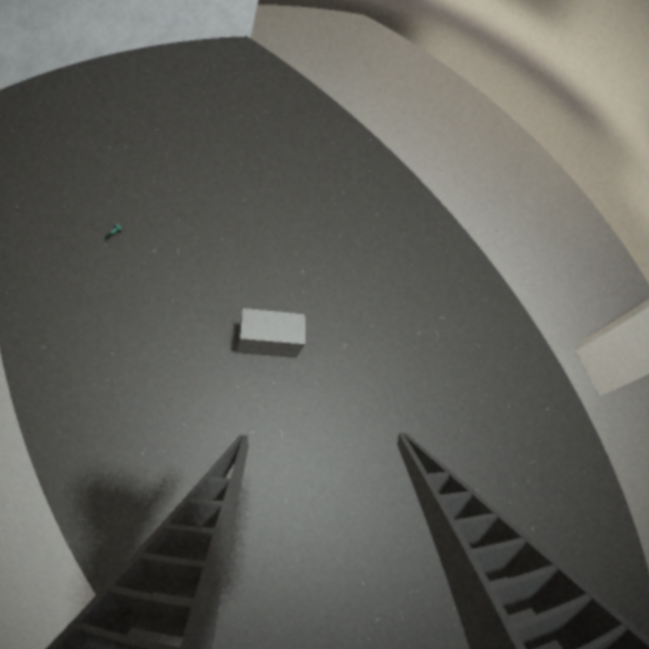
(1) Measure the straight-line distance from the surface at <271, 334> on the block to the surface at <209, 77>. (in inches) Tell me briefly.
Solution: Around 24.4 inches, point to point.
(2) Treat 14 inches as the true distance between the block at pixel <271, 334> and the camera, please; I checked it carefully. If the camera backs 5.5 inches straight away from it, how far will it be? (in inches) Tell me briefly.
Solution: That would be 19.5 inches.
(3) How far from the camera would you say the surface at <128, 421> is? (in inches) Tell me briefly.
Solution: The camera is 12.1 inches from the surface at <128, 421>.
